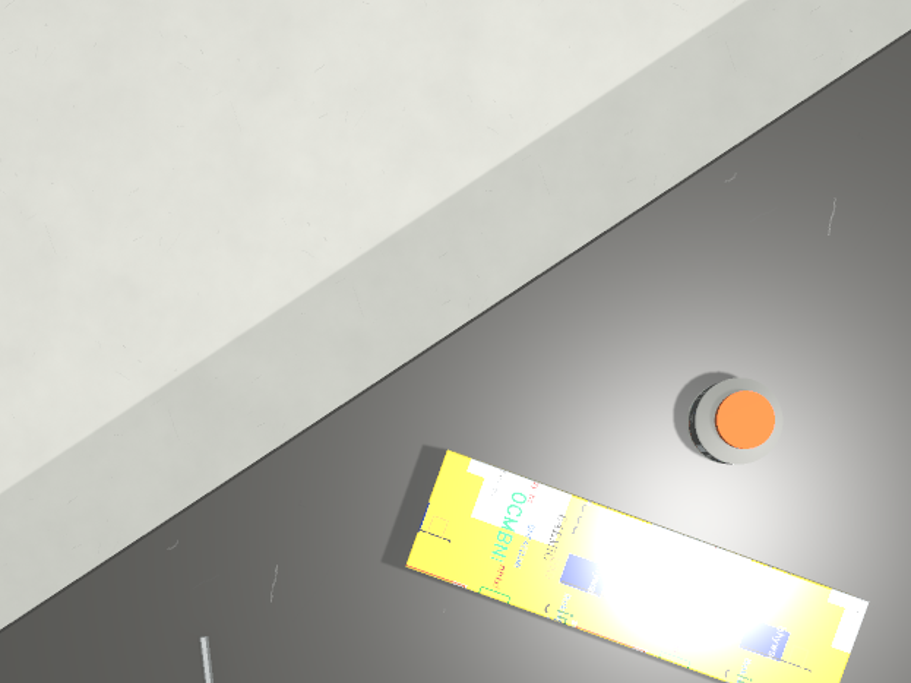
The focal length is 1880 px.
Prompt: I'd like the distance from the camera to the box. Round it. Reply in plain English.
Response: The scene depth at the box is 100 cm.

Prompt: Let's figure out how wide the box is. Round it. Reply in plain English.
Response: For the box, the width is 7 cm.

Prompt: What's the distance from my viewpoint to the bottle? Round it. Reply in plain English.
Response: The distance between the lens and the bottle is 97 cm.

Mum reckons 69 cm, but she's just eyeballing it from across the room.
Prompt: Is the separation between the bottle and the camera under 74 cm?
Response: no

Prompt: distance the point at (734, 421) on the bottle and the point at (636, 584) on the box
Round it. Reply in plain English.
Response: The 3D distance between the point at (734, 421) on the bottle and the point at (636, 584) on the box comes to 10 cm.

